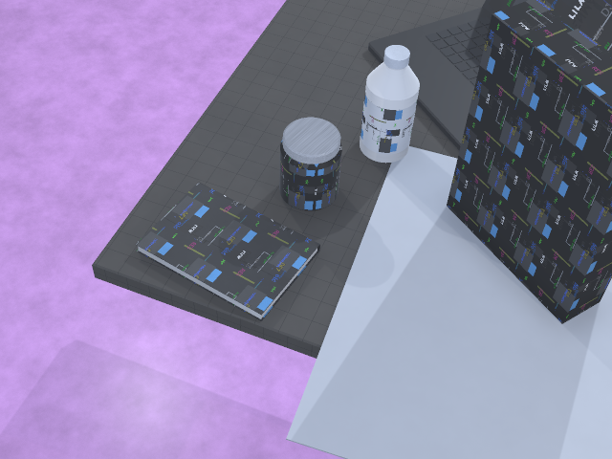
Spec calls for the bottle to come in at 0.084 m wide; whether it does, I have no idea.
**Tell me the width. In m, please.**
0.062

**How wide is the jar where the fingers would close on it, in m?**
0.07

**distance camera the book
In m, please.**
0.99

